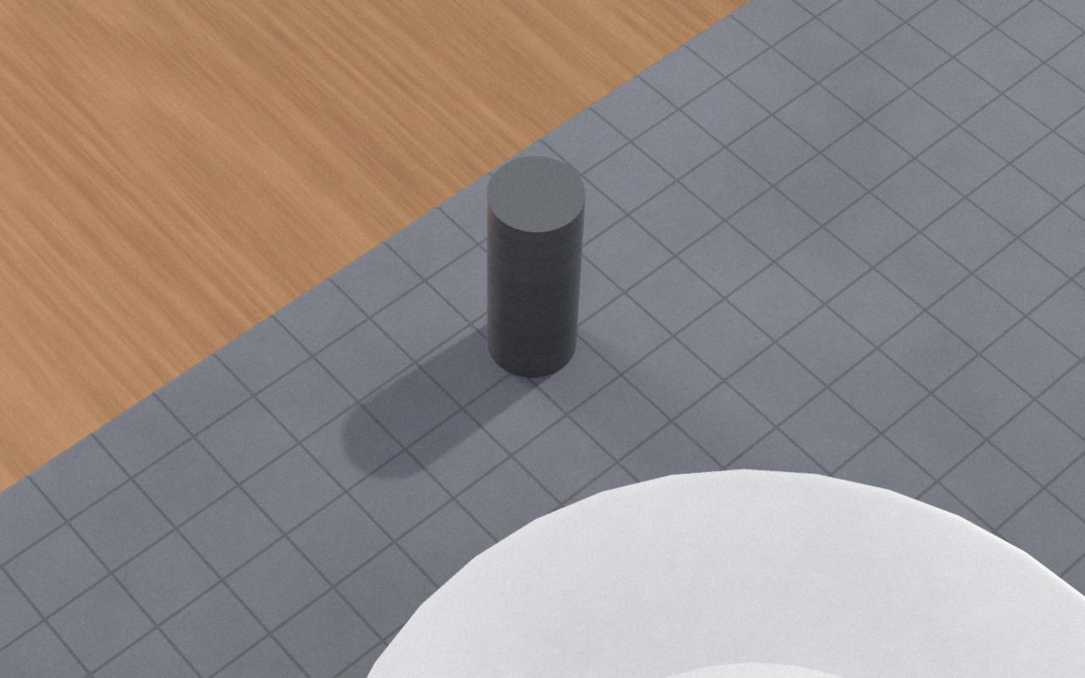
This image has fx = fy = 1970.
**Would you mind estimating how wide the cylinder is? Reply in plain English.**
In reality, the cylinder is 2.4 centimetres wide.

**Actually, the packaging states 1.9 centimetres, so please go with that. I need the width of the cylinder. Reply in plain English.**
Edge to edge, the cylinder spans 1.9 centimetres.

